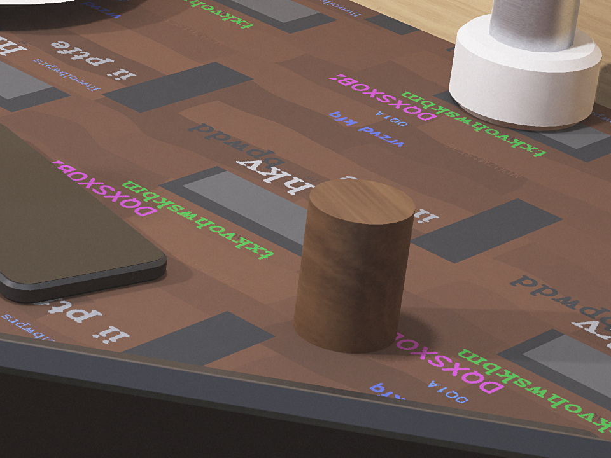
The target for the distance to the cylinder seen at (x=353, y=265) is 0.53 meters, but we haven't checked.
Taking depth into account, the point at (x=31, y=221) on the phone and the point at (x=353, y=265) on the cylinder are 0.145 meters apart.
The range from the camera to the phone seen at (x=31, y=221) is 1.012 meters.
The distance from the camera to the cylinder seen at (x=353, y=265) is 0.943 meters.
